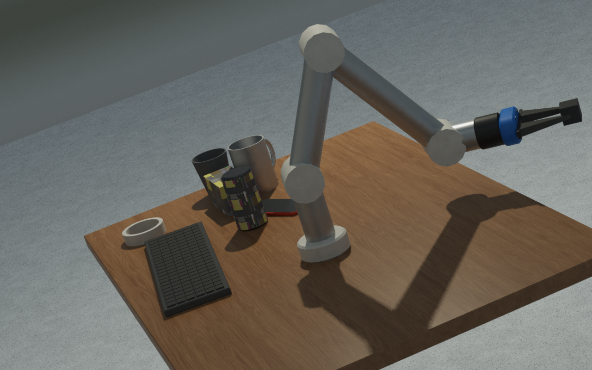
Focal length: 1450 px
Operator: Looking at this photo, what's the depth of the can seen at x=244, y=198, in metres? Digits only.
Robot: 2.96
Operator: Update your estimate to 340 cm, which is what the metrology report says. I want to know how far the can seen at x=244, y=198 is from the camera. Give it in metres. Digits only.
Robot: 3.4
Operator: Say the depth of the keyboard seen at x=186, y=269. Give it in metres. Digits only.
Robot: 3.27
